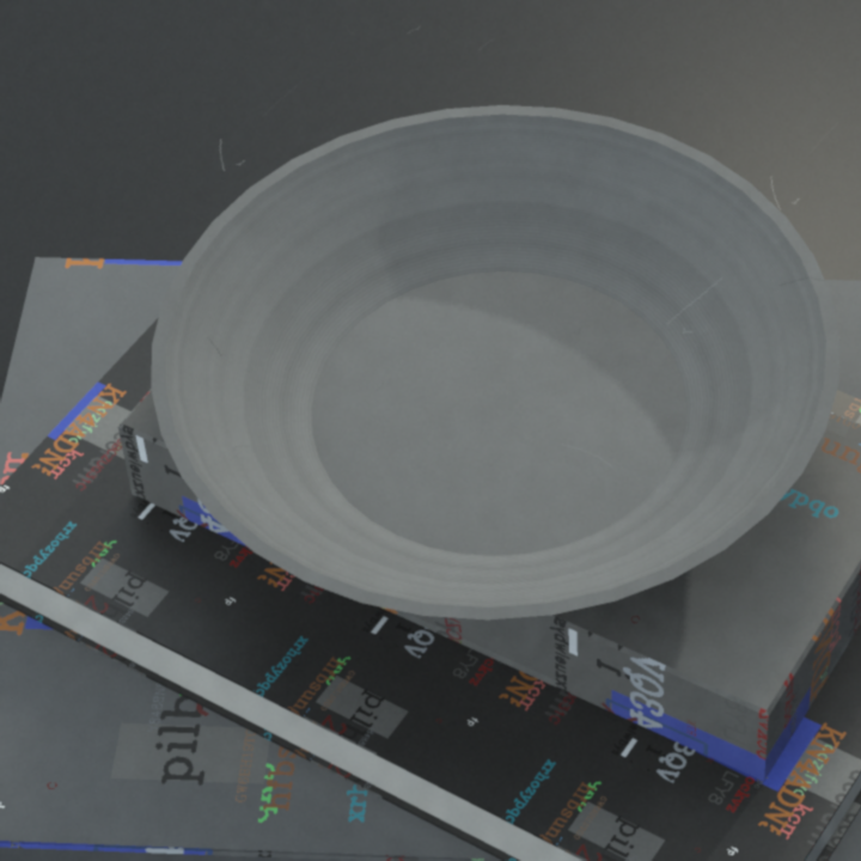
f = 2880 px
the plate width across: 14.4 cm.
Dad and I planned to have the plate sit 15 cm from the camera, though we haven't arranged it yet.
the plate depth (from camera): 63.3 cm.
